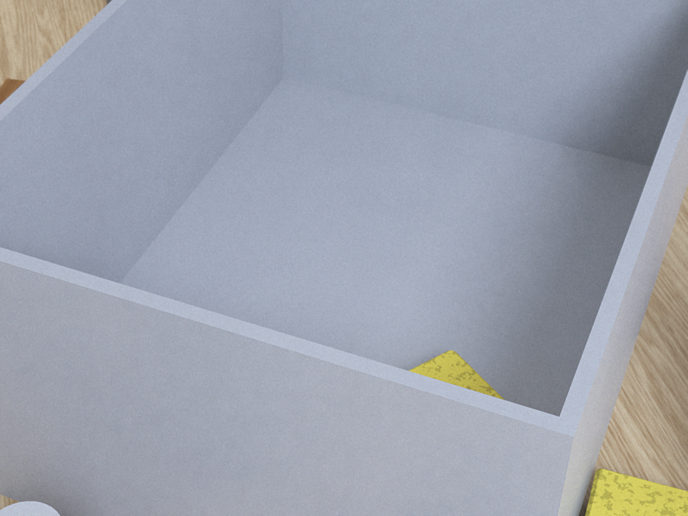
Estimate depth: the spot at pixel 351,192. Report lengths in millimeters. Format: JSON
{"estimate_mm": 812}
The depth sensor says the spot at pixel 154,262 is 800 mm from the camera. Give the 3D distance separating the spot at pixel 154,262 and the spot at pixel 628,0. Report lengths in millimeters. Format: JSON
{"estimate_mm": 346}
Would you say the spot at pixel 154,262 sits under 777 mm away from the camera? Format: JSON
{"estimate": false}
